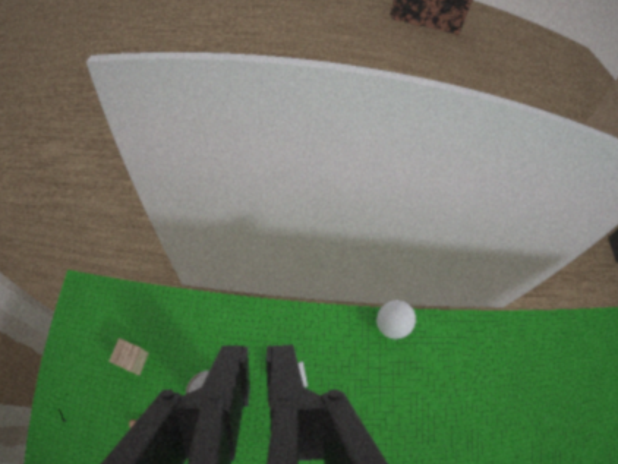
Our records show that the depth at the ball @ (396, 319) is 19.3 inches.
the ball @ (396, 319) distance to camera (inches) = 19.3
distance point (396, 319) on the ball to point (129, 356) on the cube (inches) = 15.1
